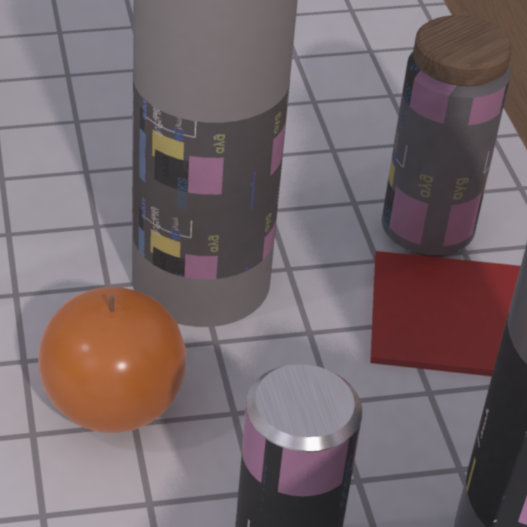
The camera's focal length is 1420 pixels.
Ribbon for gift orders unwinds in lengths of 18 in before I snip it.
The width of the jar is 2.3 in.
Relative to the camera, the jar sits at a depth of 33.3 in.
